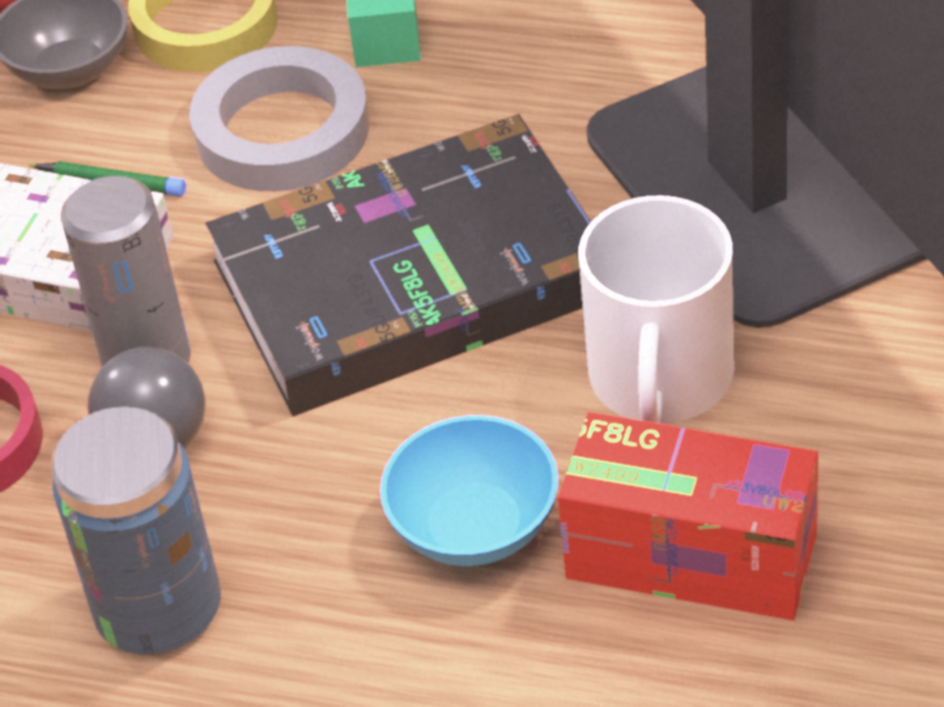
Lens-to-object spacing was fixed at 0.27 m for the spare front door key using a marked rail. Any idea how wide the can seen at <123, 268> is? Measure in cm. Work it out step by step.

Distance ≈ 144.0 cm
Endpoints: (79, 285), (169, 263)
Apparent span = √((169 - 79)² + (285 - 263)²) = 93 px
Focal length ≈ 2520 px
Physical span = distance × apparent span / focal length = 144.0 × 93 / 2520 = 5.3 cm
